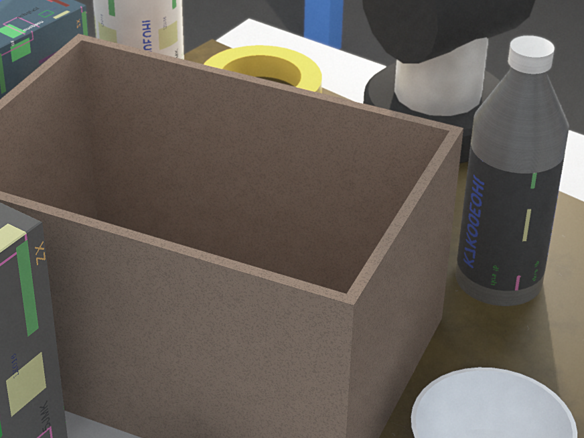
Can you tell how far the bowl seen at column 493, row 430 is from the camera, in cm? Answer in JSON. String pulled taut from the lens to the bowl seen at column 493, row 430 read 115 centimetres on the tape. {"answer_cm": 115}
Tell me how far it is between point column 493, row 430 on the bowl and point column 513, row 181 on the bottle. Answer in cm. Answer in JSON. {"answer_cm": 22.8}
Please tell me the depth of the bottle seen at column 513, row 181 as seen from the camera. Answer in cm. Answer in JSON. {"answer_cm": 120.2}
